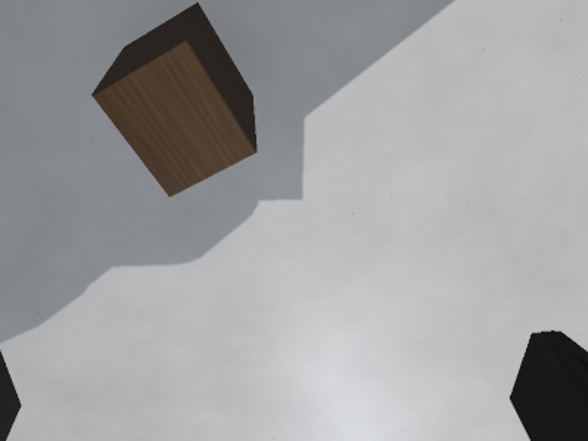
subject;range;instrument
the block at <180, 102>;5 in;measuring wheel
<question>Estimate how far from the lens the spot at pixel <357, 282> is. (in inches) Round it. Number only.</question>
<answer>9</answer>
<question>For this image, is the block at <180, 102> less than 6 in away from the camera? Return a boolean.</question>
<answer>true</answer>
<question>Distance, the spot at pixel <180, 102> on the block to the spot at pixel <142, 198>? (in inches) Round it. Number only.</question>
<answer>3</answer>
